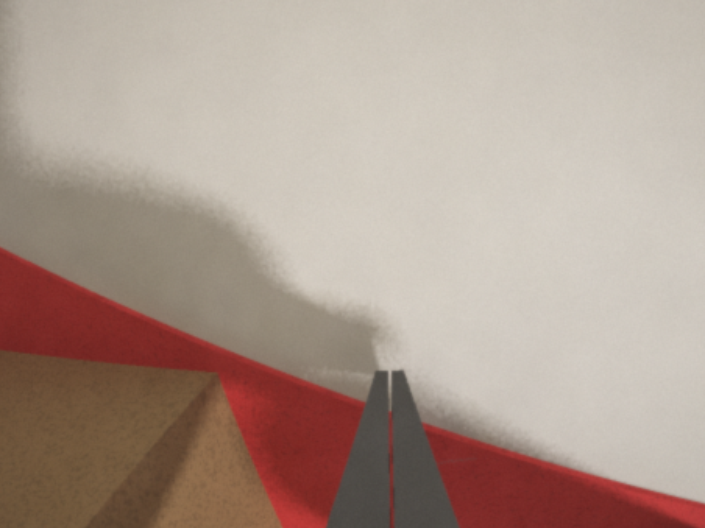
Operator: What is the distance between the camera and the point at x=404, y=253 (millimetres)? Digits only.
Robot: 105
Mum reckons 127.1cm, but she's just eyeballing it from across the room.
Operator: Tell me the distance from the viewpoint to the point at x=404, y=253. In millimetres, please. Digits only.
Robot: 105
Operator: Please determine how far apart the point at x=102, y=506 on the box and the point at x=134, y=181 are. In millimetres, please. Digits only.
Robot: 81
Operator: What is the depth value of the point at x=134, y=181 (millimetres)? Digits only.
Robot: 121
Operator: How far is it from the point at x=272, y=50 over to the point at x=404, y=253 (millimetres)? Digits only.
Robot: 52
